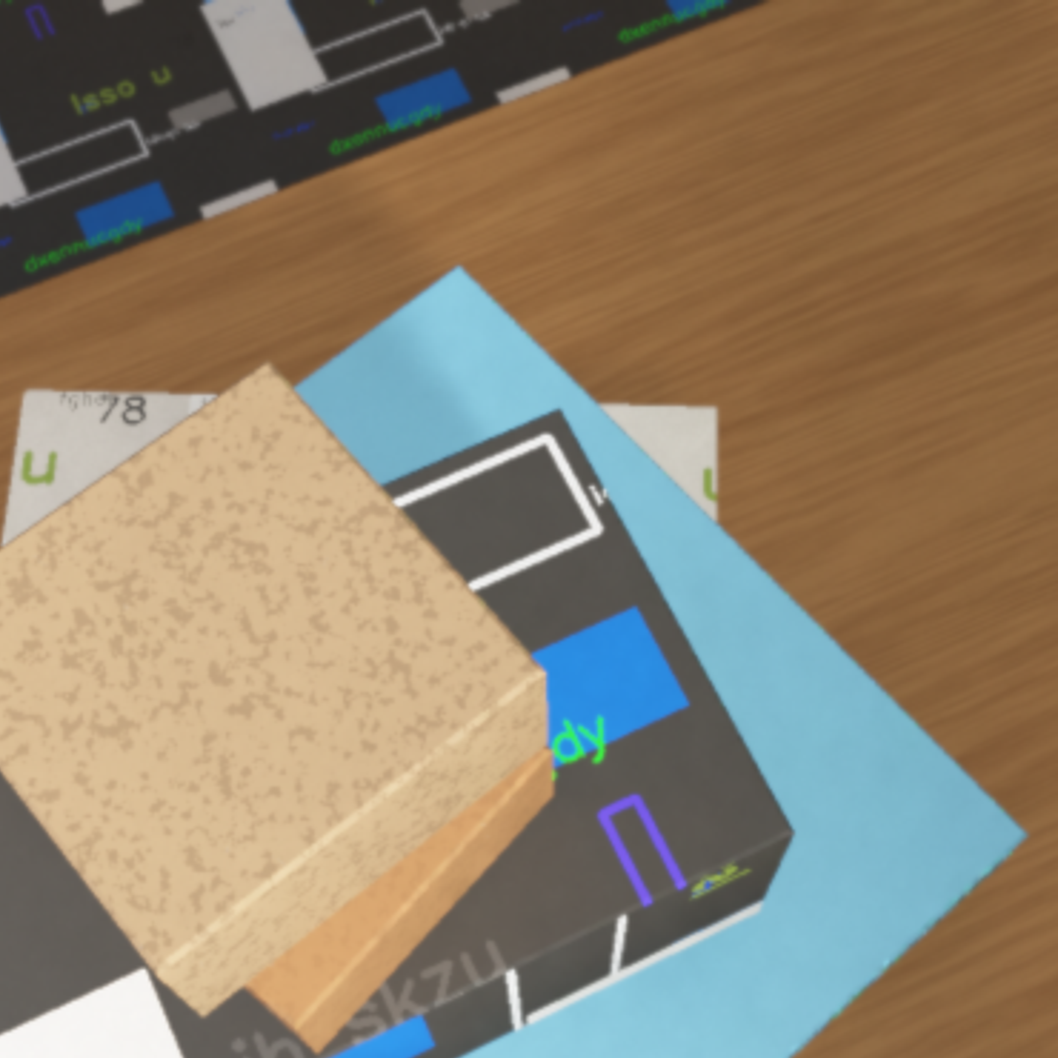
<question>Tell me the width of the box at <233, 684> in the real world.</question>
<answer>~62 millimeters</answer>
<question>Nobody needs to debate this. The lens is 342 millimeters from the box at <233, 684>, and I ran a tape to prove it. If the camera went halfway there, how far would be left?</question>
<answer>171 millimeters</answer>
